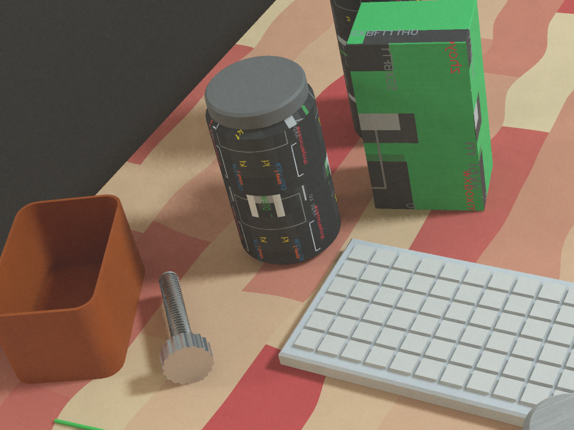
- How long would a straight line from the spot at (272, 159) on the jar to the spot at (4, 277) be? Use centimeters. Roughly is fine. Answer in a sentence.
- A string stretched from the spot at (272, 159) on the jar to the spot at (4, 277) would measure 23 cm.
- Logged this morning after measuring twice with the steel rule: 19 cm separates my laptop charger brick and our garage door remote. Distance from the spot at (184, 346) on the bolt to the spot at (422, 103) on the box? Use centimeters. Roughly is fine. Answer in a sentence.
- The direct distance between the spot at (422, 103) on the box and the spot at (184, 346) on the bolt works out to 26 cm.
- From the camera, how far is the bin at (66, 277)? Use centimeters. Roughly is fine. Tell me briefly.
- The bin at (66, 277) sits 100 cm from the camera.
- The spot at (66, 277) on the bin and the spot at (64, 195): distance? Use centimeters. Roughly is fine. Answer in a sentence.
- A string stretched from the spot at (66, 277) on the bin to the spot at (64, 195) would measure 57 cm.
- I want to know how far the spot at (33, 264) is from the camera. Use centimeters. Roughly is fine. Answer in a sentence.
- The distance between the lens and the spot at (33, 264) is 97 cm.
